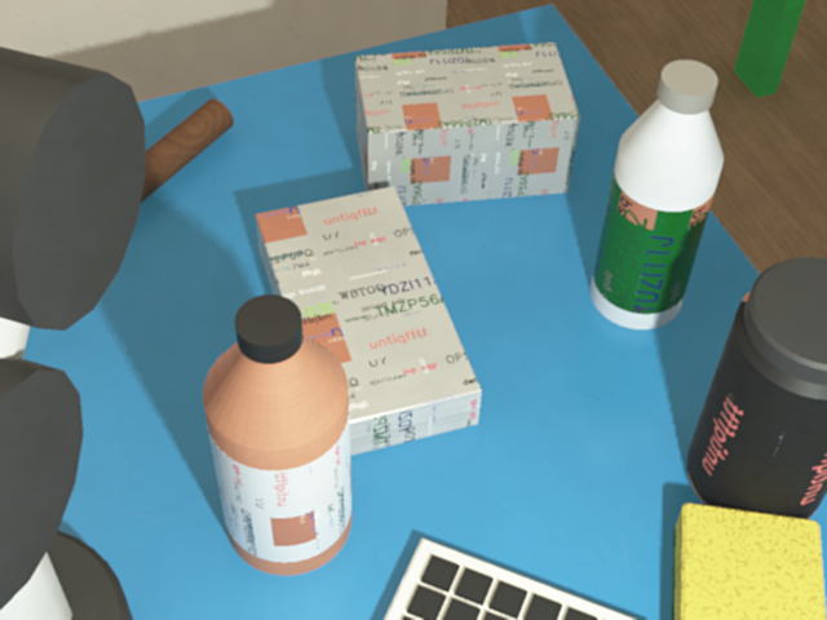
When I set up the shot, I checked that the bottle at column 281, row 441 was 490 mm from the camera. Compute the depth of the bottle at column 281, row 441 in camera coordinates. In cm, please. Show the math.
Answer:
Distance from the camera ≈ 49.0 cm, as given
So the depth is 49.0 cm.
